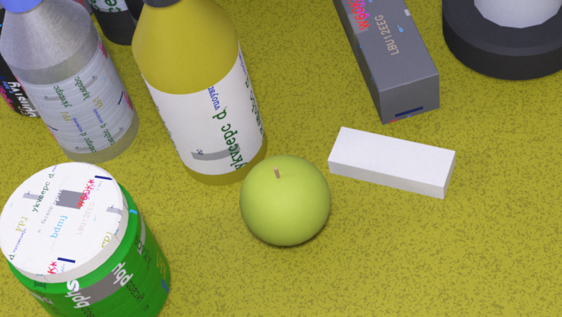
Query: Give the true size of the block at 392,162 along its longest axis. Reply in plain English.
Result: The longest visible dimension of the block at 392,162 is 85 millimeters.
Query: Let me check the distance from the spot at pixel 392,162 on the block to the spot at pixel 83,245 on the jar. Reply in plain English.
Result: The straight-line distance between the spot at pixel 392,162 on the block and the spot at pixel 83,245 on the jar is 221 millimeters.
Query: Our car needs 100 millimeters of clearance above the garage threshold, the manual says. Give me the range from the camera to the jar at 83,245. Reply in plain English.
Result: The jar at 83,245 sits 494 millimeters from the camera.
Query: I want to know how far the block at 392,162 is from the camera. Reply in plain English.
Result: The distance from the camera to the block at 392,162 is 596 millimeters.
